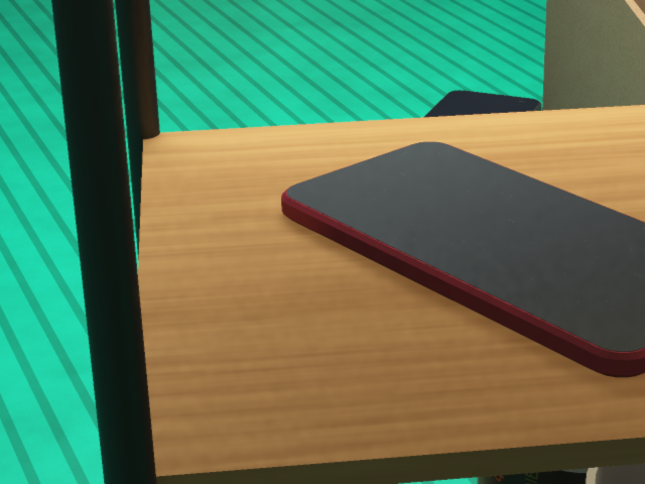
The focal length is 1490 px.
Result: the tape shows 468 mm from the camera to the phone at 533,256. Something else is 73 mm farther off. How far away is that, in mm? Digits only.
541
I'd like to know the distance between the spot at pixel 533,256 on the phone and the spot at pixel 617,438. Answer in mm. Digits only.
93
